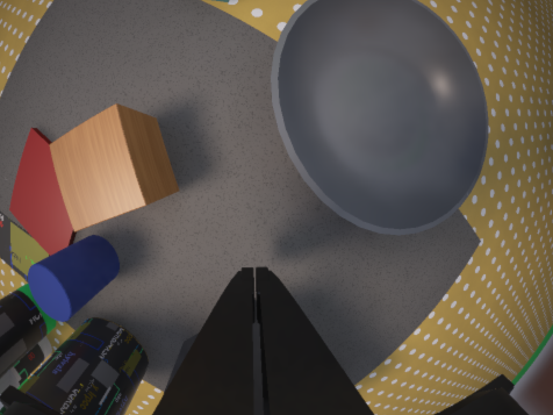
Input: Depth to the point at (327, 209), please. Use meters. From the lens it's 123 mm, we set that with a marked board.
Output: 0.123 m
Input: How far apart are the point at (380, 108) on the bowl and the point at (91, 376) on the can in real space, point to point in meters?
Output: Around 0.206 m
